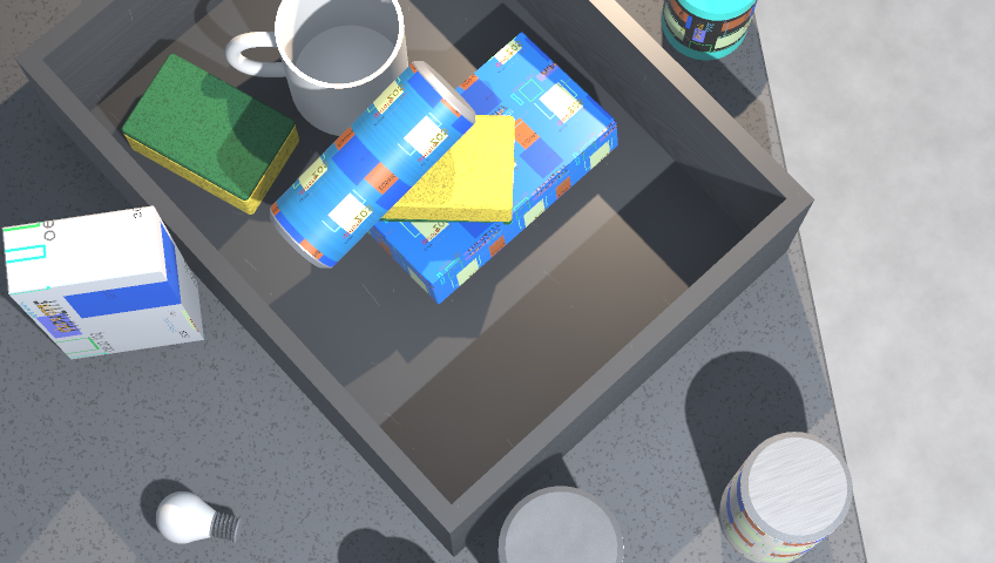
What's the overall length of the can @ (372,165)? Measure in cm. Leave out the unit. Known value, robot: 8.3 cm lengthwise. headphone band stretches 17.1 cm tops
8.3
